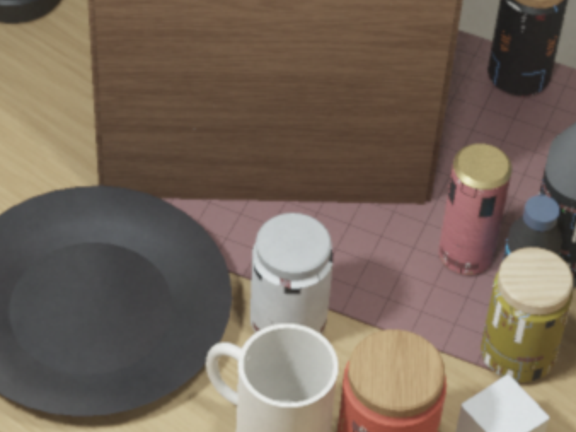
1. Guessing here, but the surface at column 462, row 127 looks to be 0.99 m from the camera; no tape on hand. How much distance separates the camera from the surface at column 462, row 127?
1.83 m
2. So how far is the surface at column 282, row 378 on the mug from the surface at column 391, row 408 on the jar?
0.15 m
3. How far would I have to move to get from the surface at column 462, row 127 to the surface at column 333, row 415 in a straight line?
0.37 m
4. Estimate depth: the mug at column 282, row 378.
1.59 m
